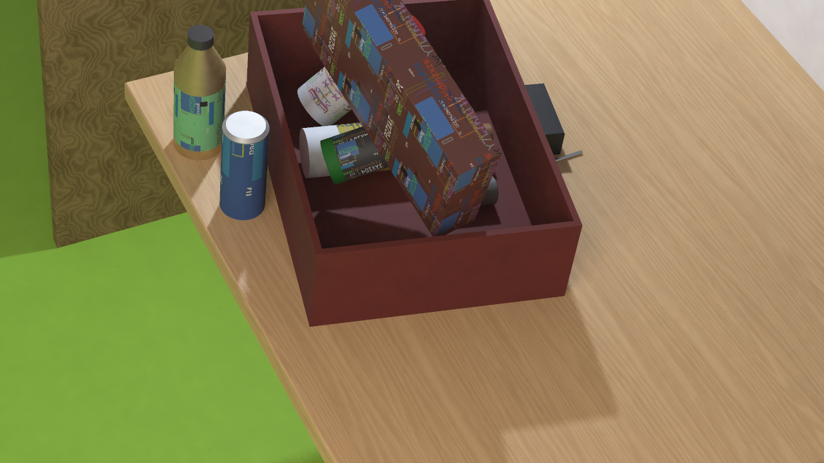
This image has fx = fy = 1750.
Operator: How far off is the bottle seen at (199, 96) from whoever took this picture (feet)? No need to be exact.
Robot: 7 feet
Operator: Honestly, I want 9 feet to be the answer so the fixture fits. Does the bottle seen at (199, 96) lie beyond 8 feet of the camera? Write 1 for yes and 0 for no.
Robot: 0
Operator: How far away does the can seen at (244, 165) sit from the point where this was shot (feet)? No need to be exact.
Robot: 6 feet
